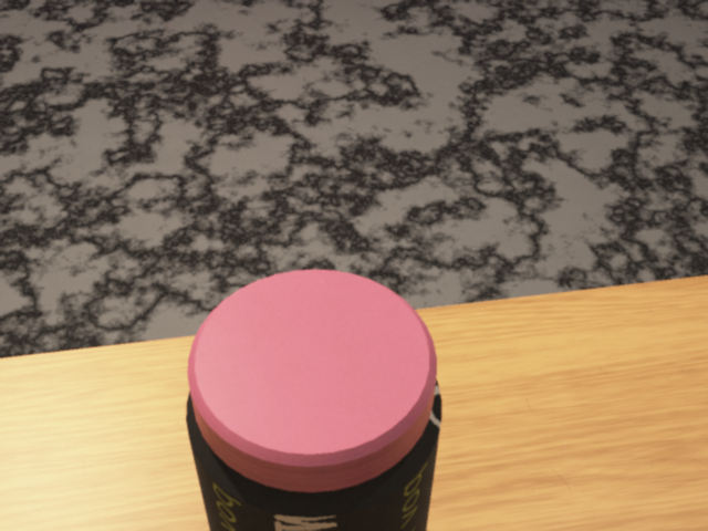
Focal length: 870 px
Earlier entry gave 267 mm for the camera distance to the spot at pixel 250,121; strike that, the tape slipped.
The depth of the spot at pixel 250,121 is 1494 mm.
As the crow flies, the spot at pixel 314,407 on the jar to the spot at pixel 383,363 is 21 mm.
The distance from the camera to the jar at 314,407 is 202 mm.
